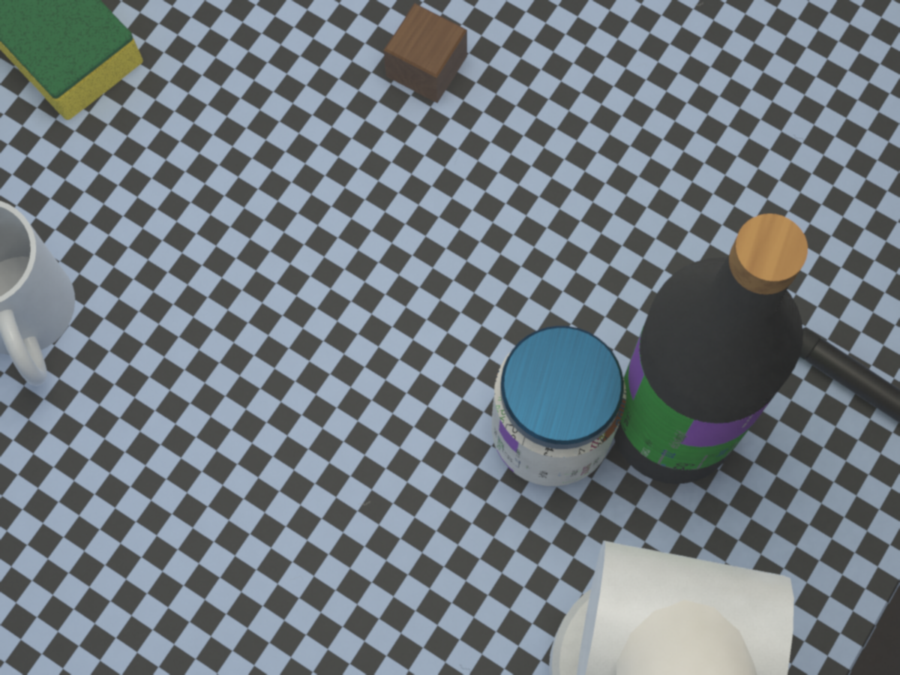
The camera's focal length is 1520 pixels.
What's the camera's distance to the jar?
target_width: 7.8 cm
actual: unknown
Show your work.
Actual size ≈ 7.2 cm
Edges: (496, 381), (616, 429)
Size in the image = √((616 − 496)² + (429 − 381)²) = 129 px
Distance from the camera = focal length × actual size / size in the image = 1520 × 7.2 / 129 = 84.8 cm
